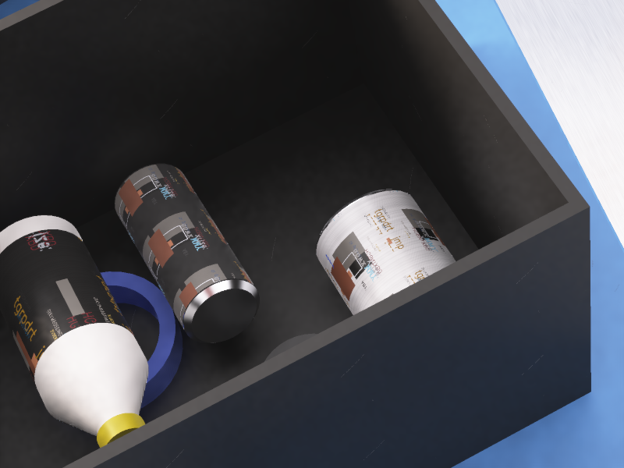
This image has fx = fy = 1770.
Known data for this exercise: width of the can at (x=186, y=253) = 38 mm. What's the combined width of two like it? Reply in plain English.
Going by the figure you gave, it's 76 mm.
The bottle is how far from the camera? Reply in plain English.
785 mm from the camera.
